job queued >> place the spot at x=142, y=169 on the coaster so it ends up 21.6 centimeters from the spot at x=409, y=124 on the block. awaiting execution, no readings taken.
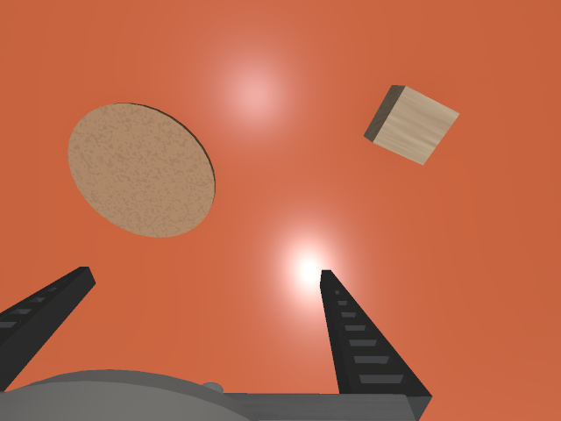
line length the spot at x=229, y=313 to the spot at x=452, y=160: 23.2 centimeters
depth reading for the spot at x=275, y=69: 14.3 centimeters
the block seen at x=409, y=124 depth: 14 centimeters
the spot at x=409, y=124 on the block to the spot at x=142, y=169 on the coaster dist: 17.3 centimeters
